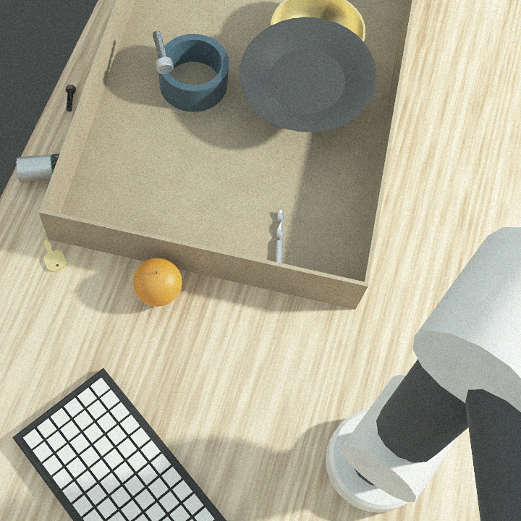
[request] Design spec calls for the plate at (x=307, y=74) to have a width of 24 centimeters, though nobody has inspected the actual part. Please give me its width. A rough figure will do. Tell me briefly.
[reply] Somewhere near 18 centimeters.
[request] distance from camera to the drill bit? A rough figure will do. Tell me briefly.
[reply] Depth: 103 centimeters.
